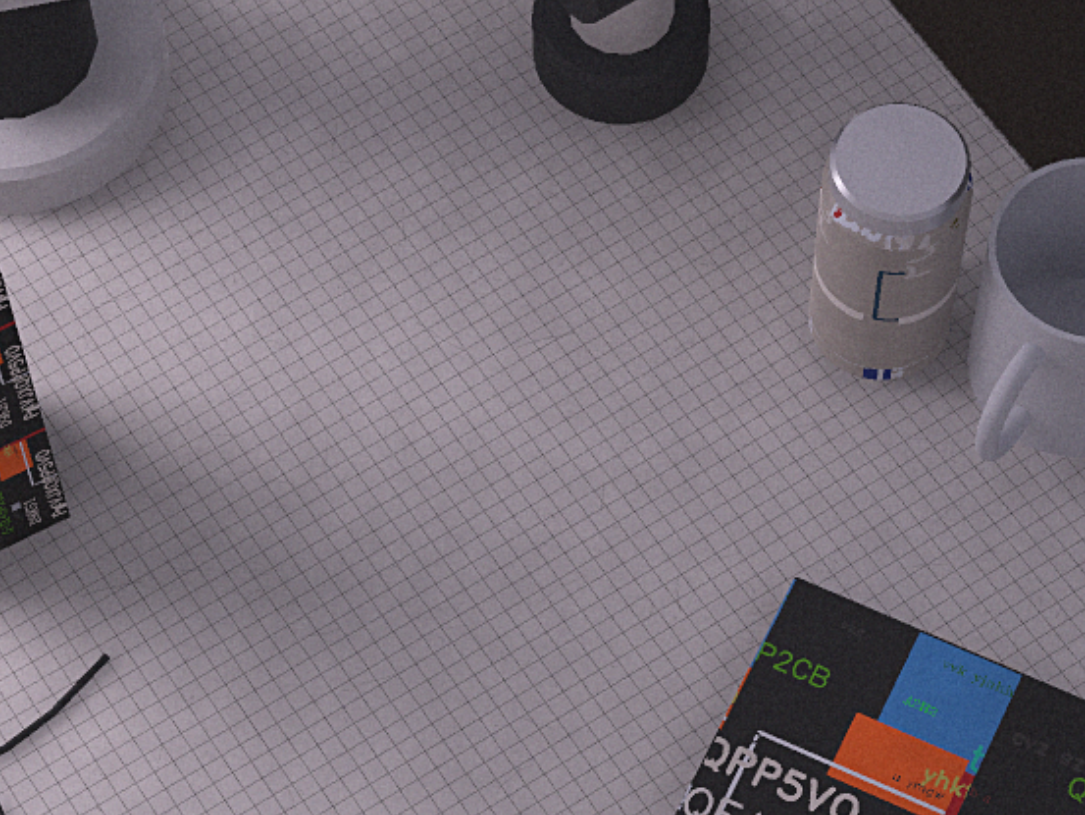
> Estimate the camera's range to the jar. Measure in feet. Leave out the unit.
4.8
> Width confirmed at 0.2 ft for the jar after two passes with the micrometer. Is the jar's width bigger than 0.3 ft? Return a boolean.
False
